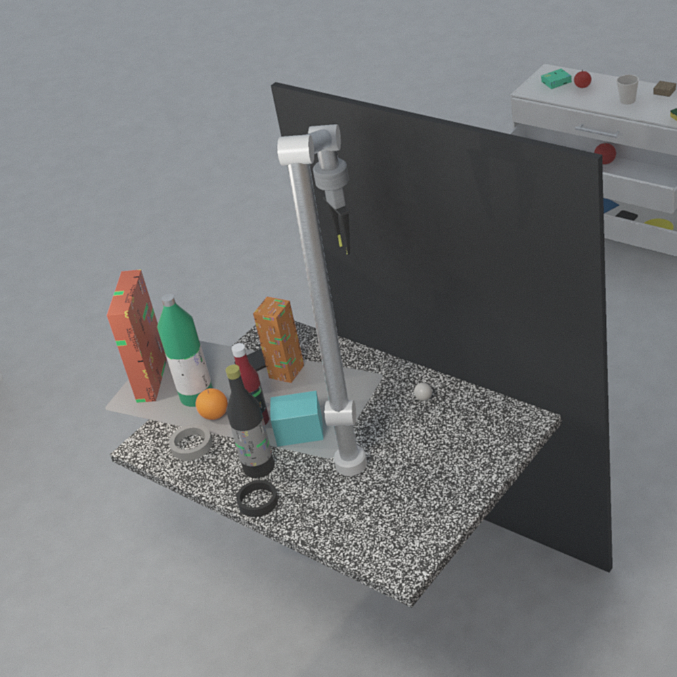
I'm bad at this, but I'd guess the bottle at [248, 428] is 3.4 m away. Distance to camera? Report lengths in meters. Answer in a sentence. In camera coordinates, the bottle at [248, 428] has a depth of 2.8 m.
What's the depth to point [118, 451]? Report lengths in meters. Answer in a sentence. The camera is separated from point [118, 451] by 3 m.
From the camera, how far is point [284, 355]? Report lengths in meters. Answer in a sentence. The camera sees point [284, 355] at a depth of 3.1 m.
